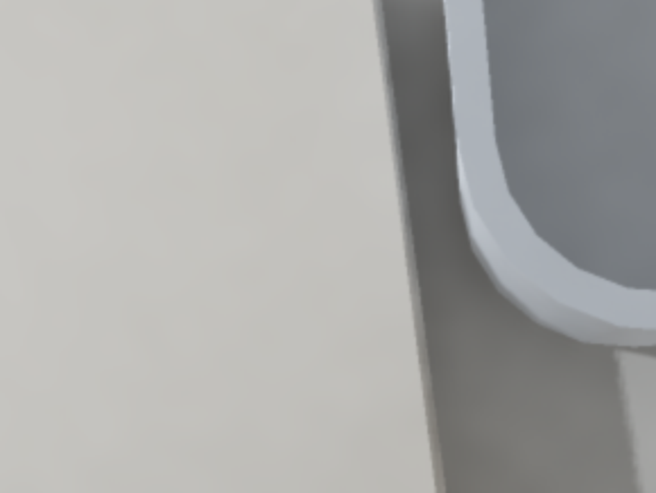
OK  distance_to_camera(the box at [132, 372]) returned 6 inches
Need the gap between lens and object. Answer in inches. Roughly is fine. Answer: 6
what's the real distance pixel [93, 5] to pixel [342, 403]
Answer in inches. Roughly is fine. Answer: 3
